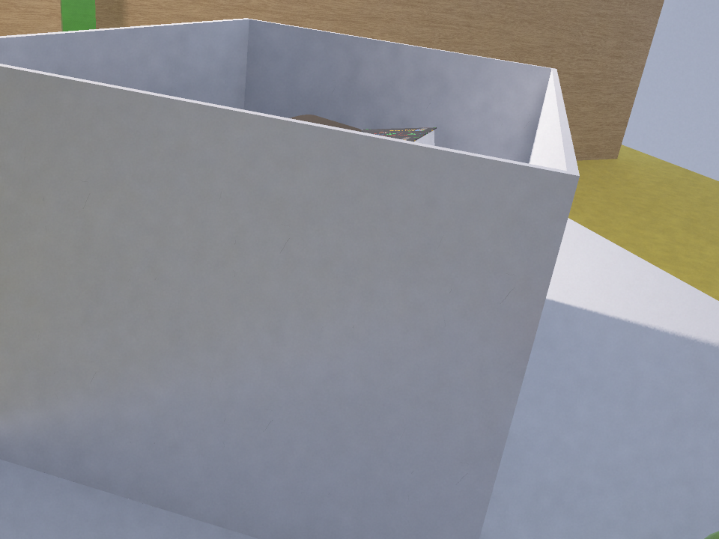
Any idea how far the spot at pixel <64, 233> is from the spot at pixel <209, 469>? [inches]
About 5.4 in.

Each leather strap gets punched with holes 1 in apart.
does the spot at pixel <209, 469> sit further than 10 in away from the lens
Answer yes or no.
Yes.

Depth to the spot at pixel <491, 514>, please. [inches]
About 15.3 in.

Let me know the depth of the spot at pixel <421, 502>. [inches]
About 12.4 in.

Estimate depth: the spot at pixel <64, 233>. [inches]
About 12.1 in.

